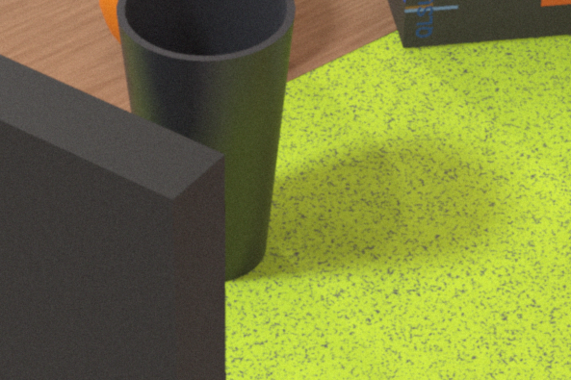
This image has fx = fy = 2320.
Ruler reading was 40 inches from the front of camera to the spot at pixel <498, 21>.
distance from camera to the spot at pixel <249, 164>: 33.9 inches
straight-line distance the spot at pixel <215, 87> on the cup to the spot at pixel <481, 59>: 8.6 inches
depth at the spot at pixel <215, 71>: 32.4 inches
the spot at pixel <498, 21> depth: 40 inches
